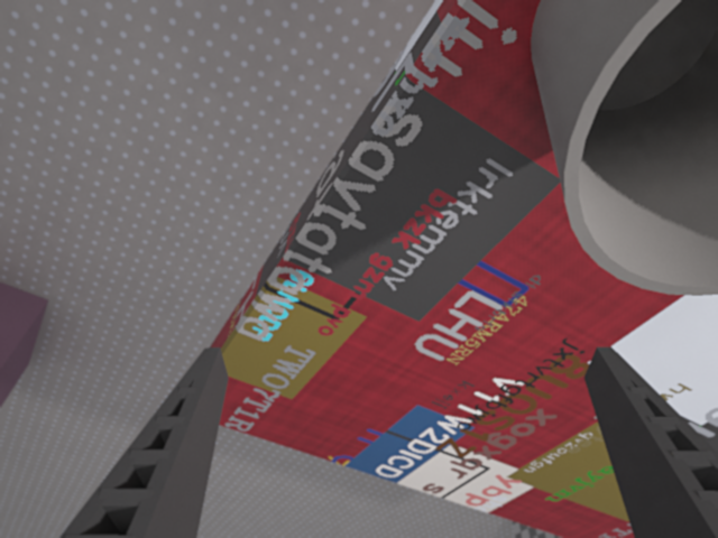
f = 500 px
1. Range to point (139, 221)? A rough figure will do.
117 cm
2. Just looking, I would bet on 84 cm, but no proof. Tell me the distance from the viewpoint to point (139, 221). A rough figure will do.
117 cm
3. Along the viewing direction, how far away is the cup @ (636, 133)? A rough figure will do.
17 cm
